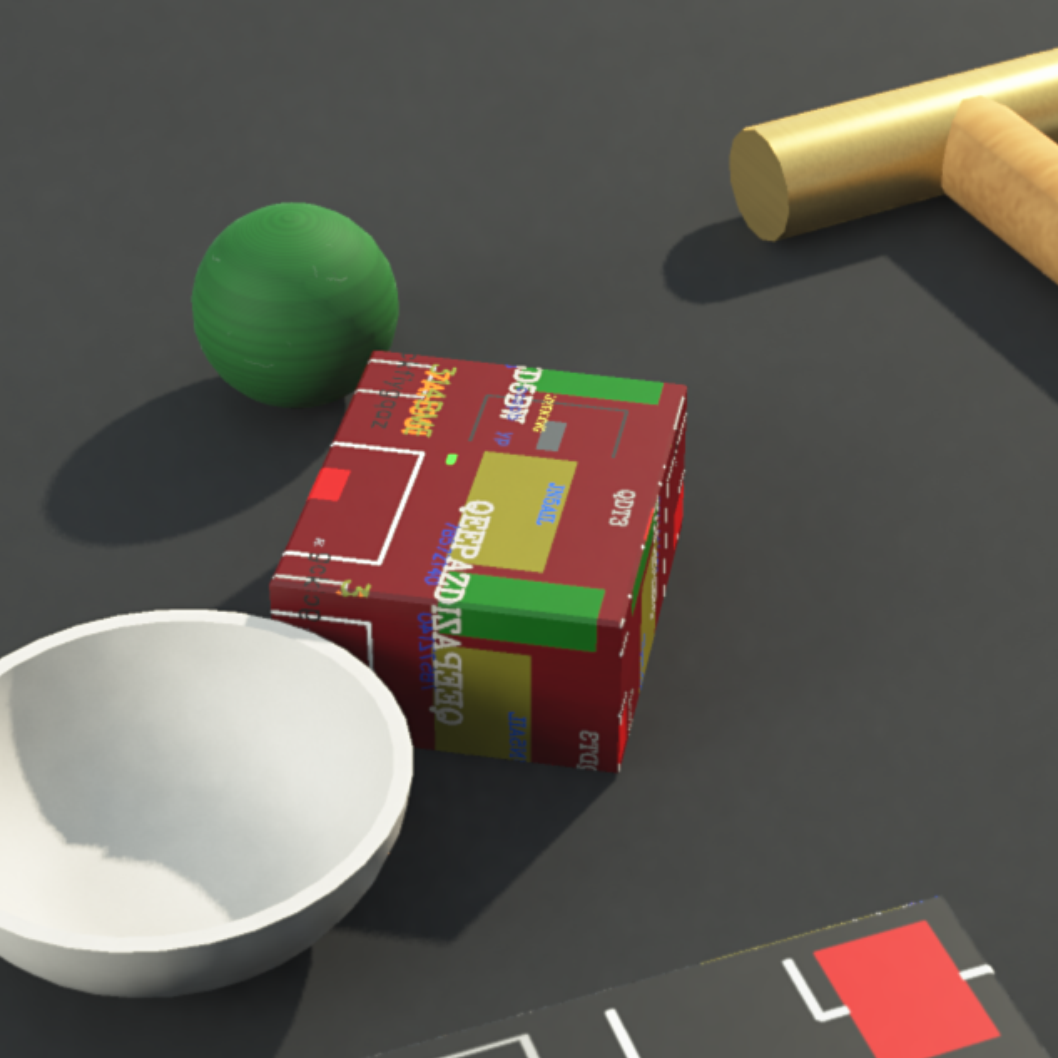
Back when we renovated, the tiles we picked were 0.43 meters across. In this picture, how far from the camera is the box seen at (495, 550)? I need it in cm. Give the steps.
Real size ≈ 7.3 cm
Edges: (292, 534), (667, 581)
Size in pixels = sqrt((667 - 292)^2 + (581 - 534)^2) = 378 px
Focal length ≈ 2670 px
Depth = focal length * real size / size in pixels = 2670 * 7.3 / 378 = 51.6 cm
